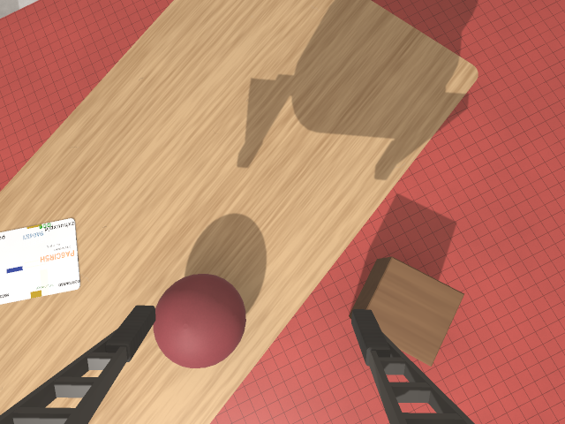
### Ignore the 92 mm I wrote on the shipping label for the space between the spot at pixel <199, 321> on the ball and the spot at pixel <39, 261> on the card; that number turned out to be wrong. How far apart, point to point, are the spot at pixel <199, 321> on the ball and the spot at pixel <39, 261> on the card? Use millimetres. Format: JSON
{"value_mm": 155}

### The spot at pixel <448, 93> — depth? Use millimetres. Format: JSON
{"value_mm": 263}

